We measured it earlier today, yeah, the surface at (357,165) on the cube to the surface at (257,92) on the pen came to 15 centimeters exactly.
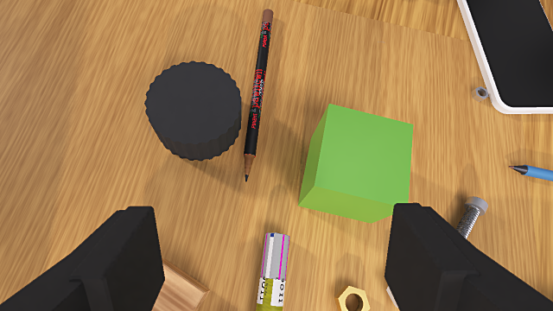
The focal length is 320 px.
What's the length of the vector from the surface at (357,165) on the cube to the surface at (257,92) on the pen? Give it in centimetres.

15

